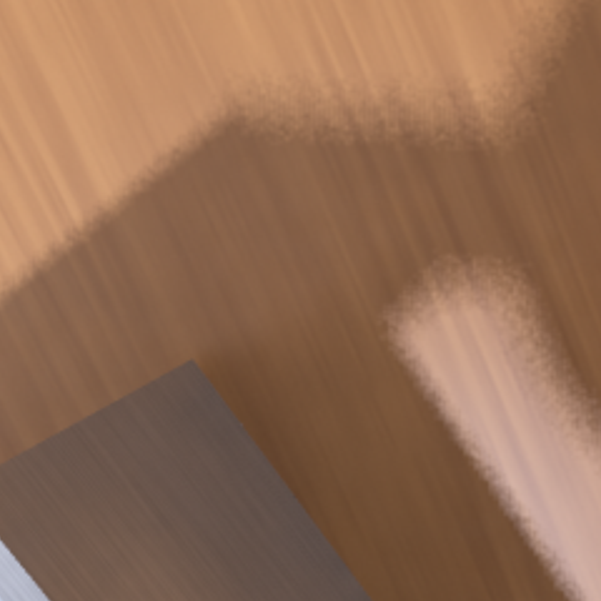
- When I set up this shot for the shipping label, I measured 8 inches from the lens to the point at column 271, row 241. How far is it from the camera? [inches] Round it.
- 8 inches
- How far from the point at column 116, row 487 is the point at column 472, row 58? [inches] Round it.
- 4 inches
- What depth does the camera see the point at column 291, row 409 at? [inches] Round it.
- 8 inches
